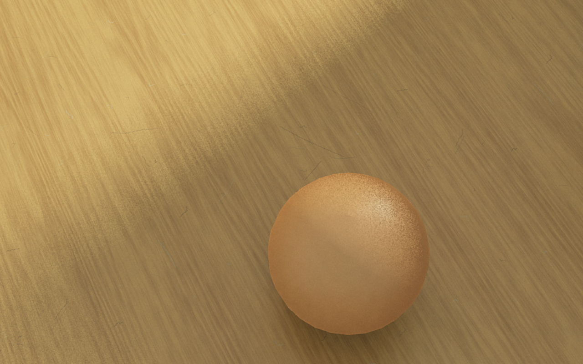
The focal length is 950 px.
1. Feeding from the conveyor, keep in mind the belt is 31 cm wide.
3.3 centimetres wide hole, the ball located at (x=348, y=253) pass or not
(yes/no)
No
